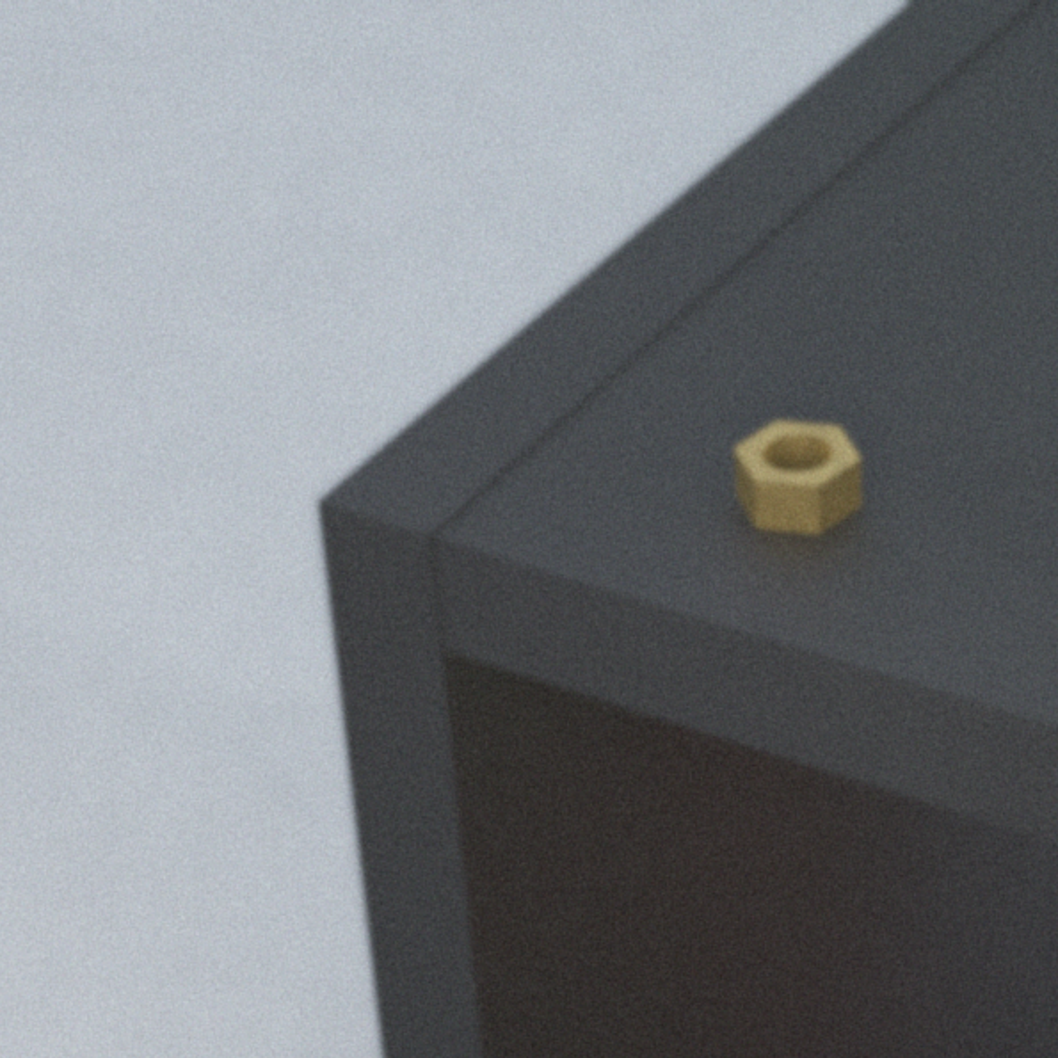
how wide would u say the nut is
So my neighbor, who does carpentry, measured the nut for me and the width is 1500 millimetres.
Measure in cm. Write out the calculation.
1500 millimetres can't be right, so I'll go by the picture.
Depth ≈ 47.5 cm
Edge pixels: (737, 477), (859, 477)
Size in pixels = 859 - 737 = 122 px
Focal length ≈ 4140 px
Physical size = depth · size in pixels / focal length = 47.5 · 122 / 4140 = 1.4 cm
